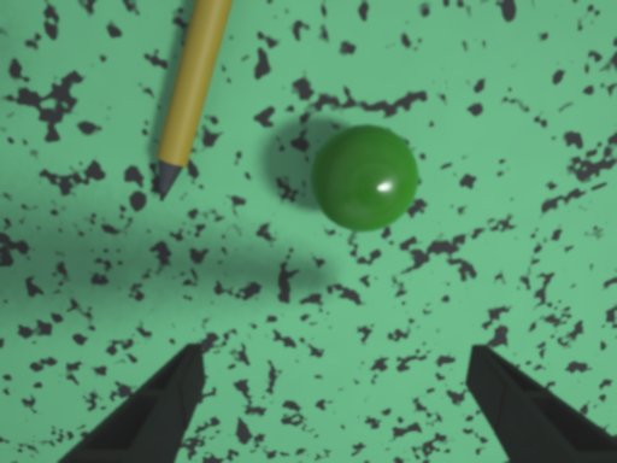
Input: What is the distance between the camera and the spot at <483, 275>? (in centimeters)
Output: 16.6 cm.
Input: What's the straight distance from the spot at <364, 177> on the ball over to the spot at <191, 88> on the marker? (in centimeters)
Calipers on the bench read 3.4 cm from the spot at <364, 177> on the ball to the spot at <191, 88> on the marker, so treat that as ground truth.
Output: 3.4 cm.
